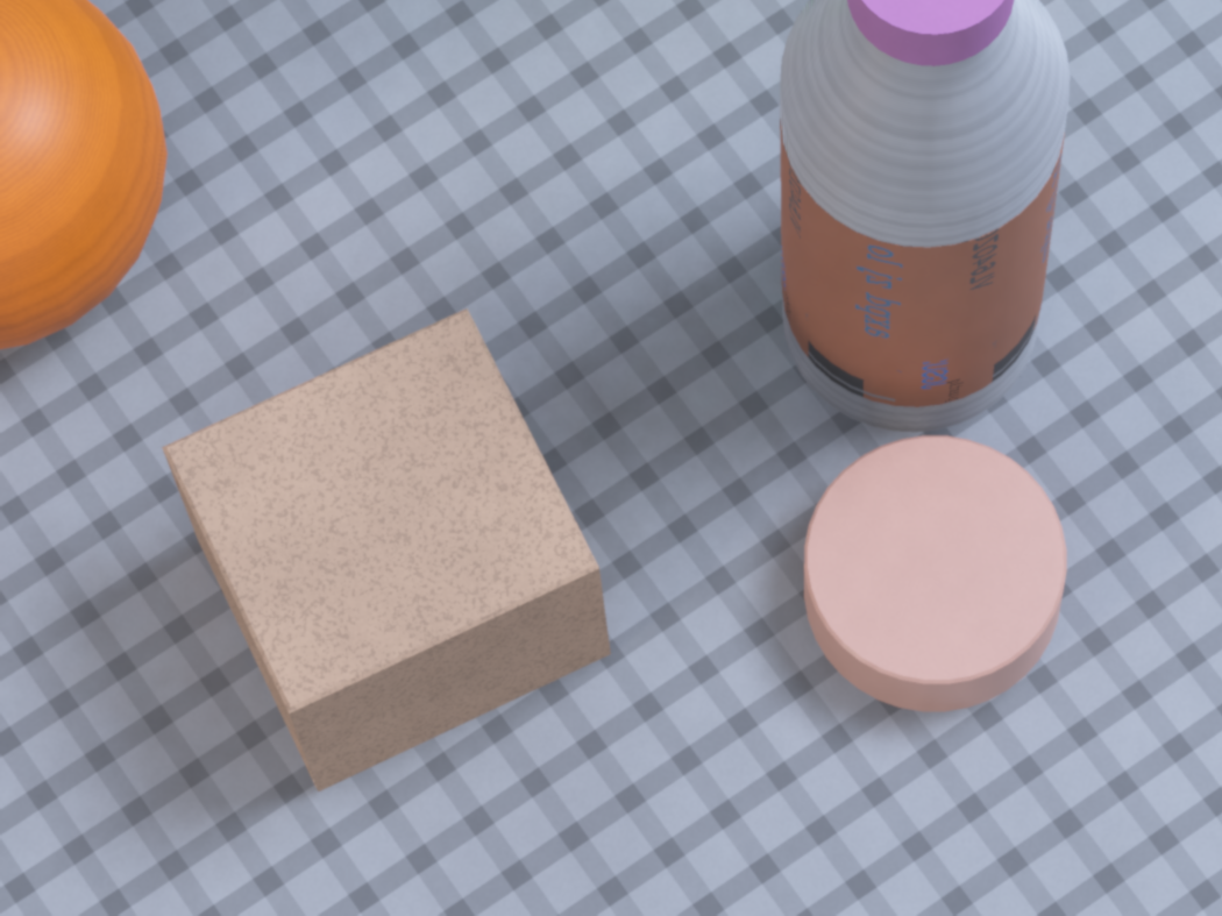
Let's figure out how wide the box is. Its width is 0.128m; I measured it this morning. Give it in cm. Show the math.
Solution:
Real size = 12.8 cm (from the question)
Answer: 12.8 cm
